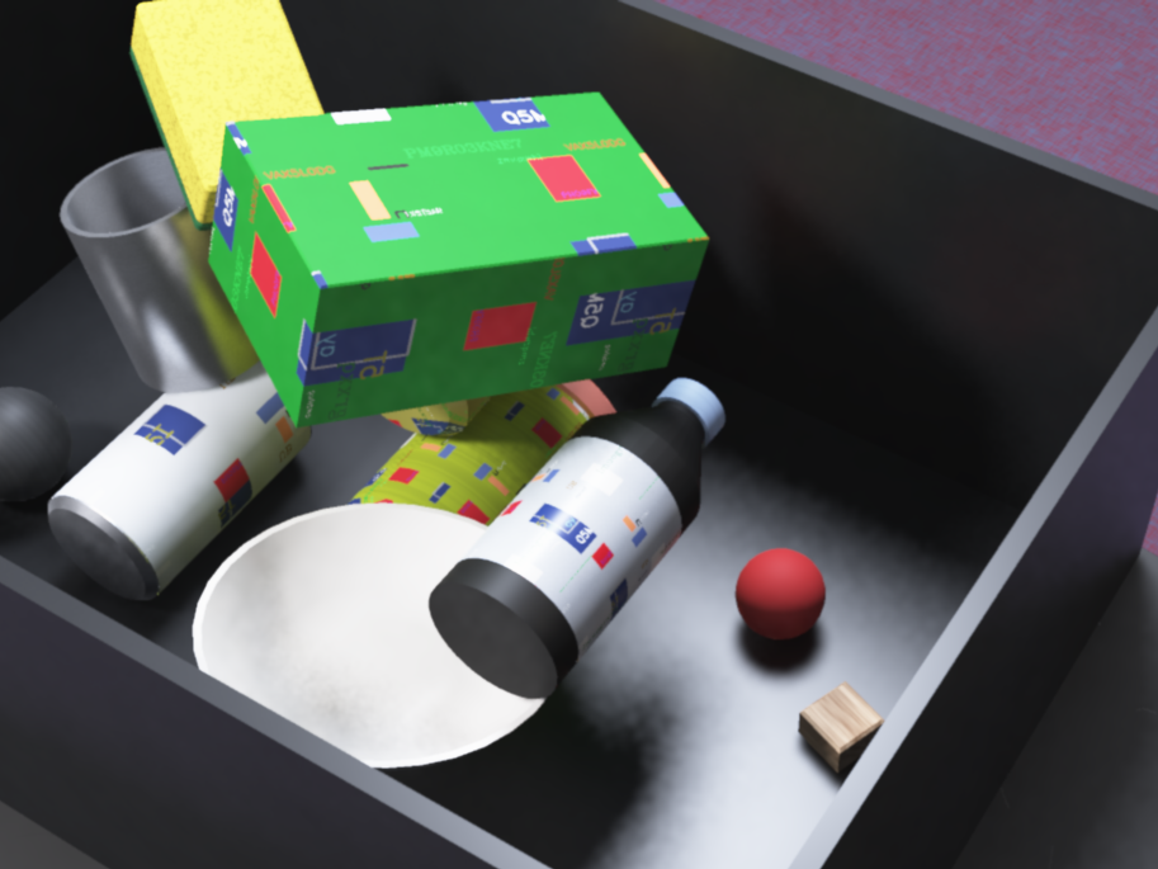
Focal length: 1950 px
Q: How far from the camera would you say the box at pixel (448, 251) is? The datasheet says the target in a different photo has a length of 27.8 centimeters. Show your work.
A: Physical span ≈ 19.9 cm
Endpoints: (217, 278), (708, 239)
Span in pixels = √((708 − 217)² + (278 − 239)²) = 493 px
Depth = focal length × physical span / span in pixels = 1950 × 19.9 / 493 = 78.7 cm
